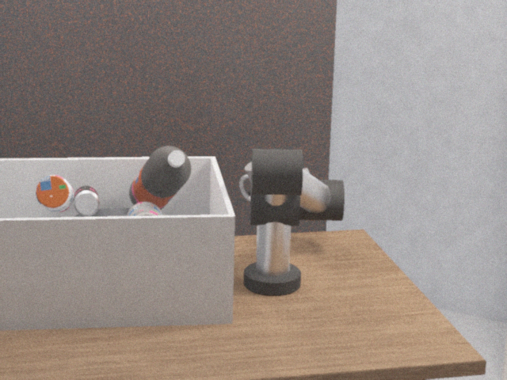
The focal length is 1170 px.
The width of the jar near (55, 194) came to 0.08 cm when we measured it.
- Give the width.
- It looks closer to 0.08 m, so I'd double-check that 0.08 cm.
